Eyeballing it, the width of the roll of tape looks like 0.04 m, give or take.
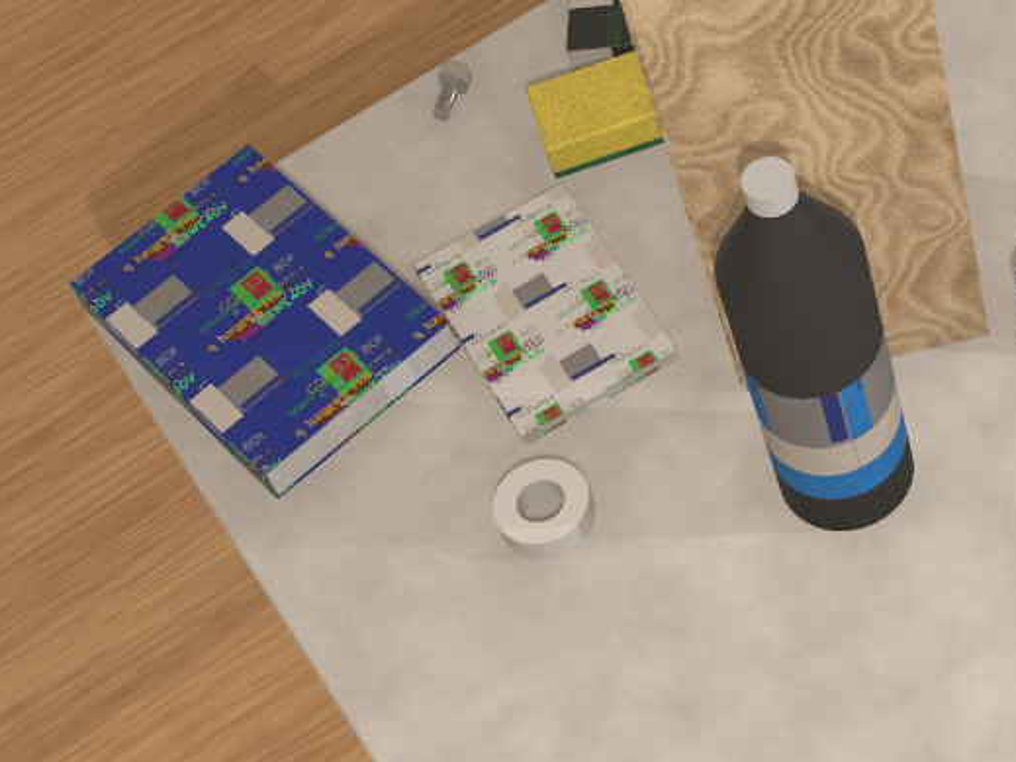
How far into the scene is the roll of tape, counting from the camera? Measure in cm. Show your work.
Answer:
True span: about 6.3 cm
Opposite edges: (500, 530), (588, 486)
Apparent span = sqrt((588 - 500)^2 + (530 - 486)^2) = 98 px
Focal length: about 2710 px
Depth = focal length * true span / apparent span = 2710 * 6.3 / 98 = 174.2 cm
